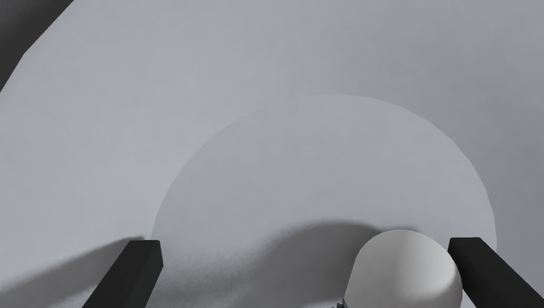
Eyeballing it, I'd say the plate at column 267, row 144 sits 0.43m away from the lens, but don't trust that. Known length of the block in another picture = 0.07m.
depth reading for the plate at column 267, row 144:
0.11m
